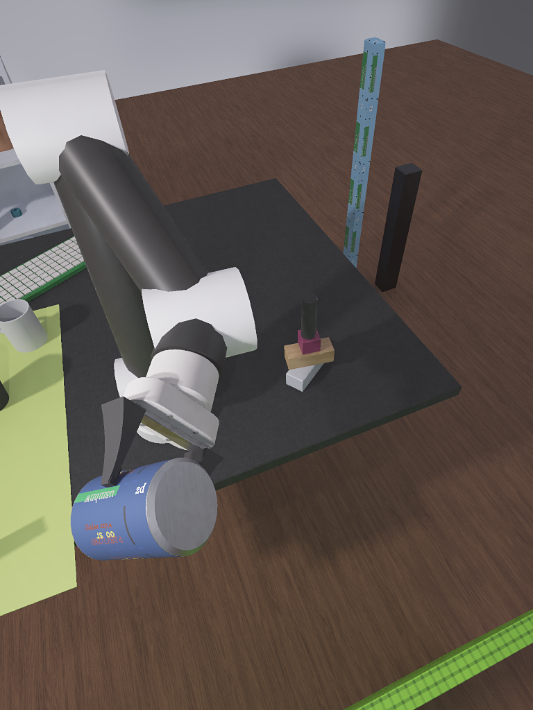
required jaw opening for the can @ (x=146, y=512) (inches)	2.8
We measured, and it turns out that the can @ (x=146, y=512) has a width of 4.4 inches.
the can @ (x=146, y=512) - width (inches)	4.4
